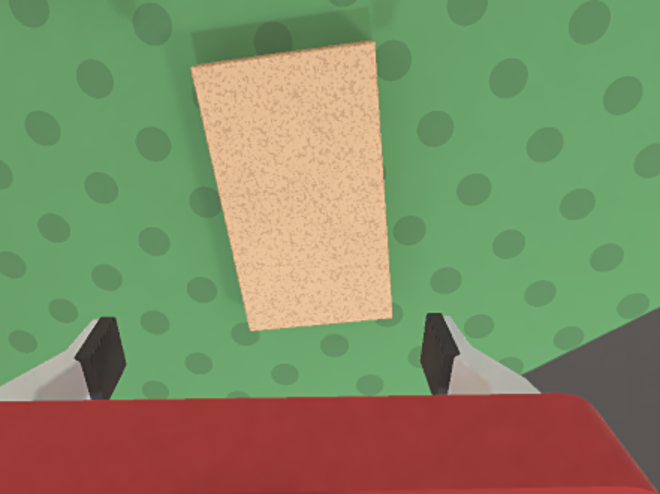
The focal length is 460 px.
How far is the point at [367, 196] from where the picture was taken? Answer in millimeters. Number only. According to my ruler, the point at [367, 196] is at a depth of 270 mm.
270
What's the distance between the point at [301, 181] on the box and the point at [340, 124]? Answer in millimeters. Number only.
40
